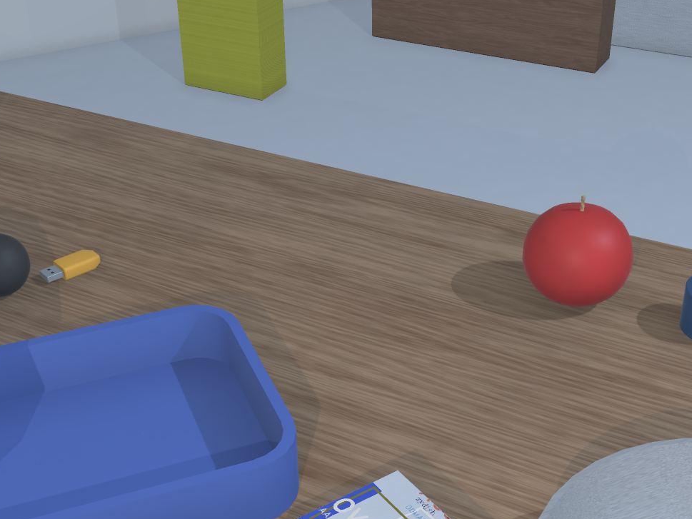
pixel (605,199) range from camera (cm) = 260
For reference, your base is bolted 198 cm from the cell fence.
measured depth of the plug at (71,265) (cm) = 77
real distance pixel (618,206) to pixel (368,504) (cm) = 215
